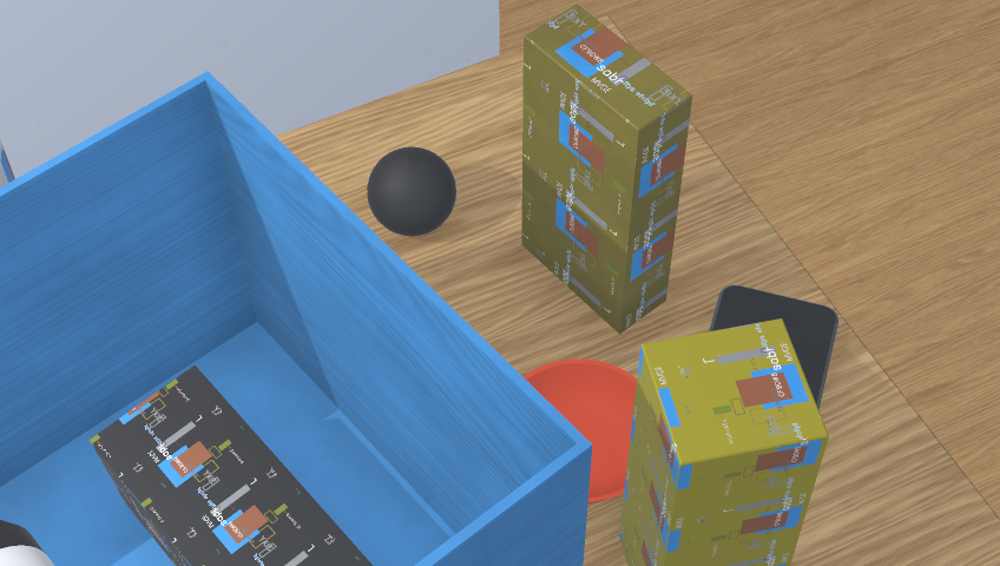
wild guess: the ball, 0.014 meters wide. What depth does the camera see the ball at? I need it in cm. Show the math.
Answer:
Actual size ≈ 5.6 cm
Opposite edges: (367, 191), (455, 191)
Size in the image = 455 − 367 = 88 px
Focal length ≈ 1620 px
Distance = focal length × actual size / size in the image = 1620 × 5.6 / 88 = 103.1 cm
